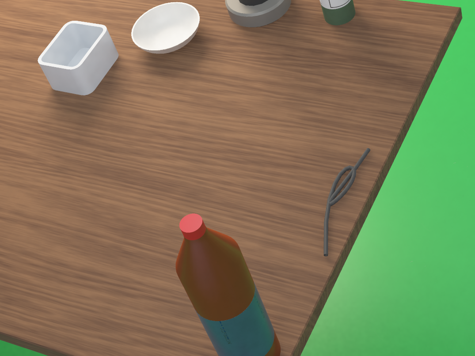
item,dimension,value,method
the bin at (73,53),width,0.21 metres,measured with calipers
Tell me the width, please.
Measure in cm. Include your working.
Real size ≈ 21.0 cm, as given
No estimate is needed, so the answer is 21.0 cm.
